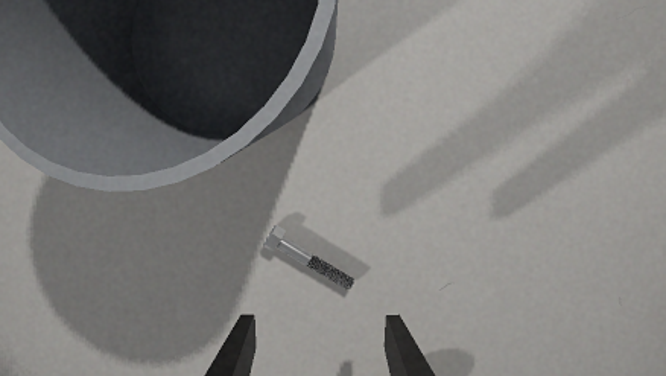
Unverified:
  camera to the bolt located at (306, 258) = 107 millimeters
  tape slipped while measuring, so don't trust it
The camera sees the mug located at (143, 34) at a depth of 185 millimeters.
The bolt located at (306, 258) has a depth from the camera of 198 millimeters.
